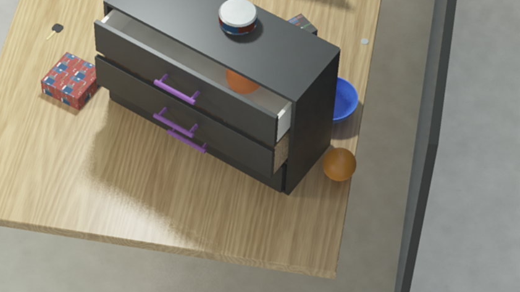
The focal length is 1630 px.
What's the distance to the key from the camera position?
13.3 feet
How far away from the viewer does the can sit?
11.7 feet
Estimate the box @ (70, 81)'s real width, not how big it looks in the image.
0.4 feet
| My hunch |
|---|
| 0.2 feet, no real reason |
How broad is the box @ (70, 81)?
0.4 feet
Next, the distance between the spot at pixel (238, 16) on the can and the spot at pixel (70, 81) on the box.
1.7 feet
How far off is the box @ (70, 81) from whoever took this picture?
12.8 feet
